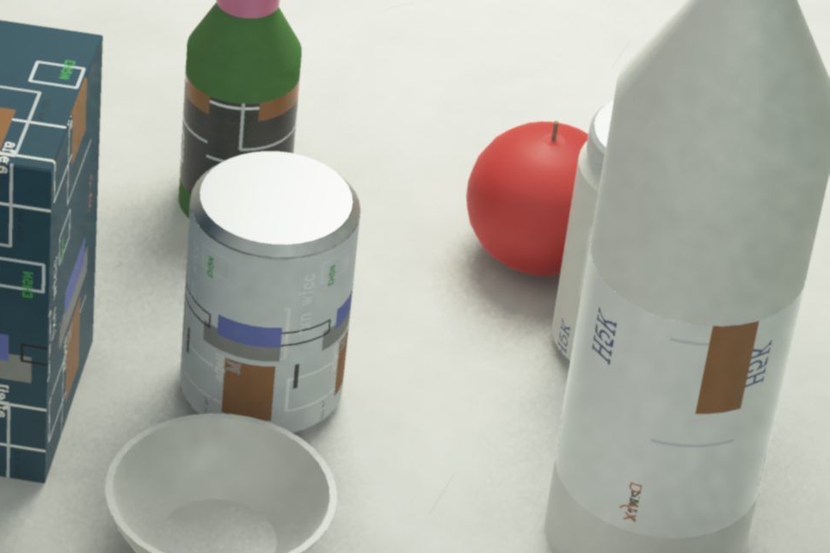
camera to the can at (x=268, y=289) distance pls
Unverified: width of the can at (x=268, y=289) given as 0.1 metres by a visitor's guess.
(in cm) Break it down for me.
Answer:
Actual size ≈ 7.3 cm
Edge pixels: (185, 282), (351, 299)
Apparent size = sqrt((351 - 185)^2 + (299 - 282)^2) = 167 px
Focal length ≈ 3080 px
Distance from the camera = focal length * actual size / apparent size = 3080 * 7.3 / 167 = 134.6 cm
